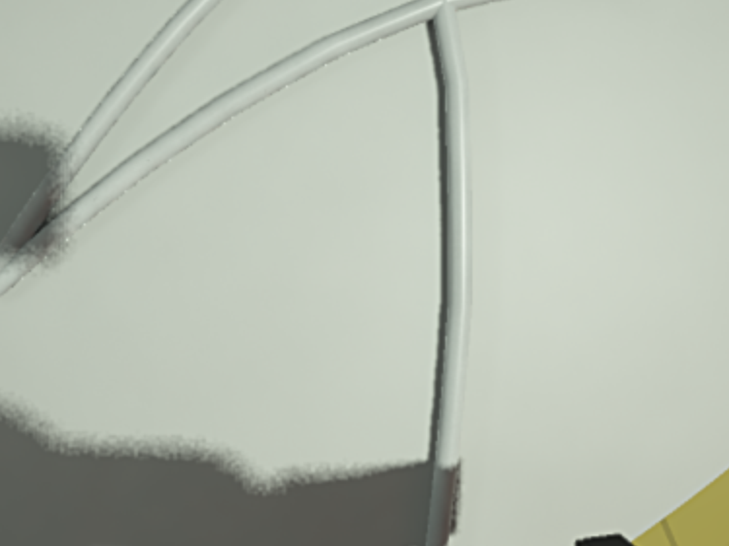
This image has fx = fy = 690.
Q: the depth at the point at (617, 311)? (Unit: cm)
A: 19.5cm
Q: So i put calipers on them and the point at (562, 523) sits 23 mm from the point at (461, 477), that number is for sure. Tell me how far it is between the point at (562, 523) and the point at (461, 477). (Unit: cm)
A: 2.3cm
